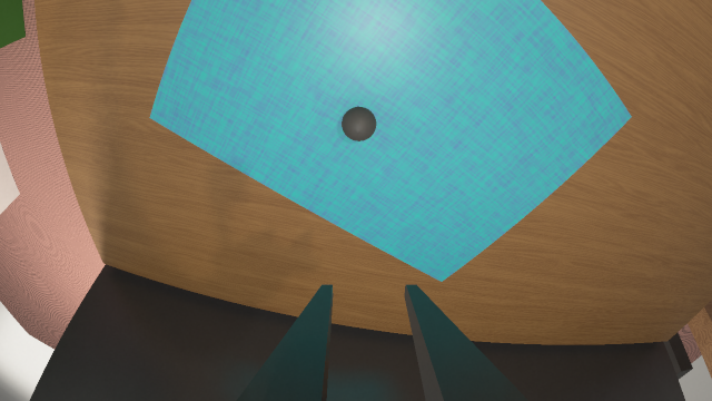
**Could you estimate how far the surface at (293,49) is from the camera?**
roughly 385 mm

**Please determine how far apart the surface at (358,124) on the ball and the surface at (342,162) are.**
roughly 92 mm

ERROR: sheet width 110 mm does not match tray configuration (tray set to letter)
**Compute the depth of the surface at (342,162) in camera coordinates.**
roughly 479 mm

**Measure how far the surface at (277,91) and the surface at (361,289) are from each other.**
roughly 399 mm

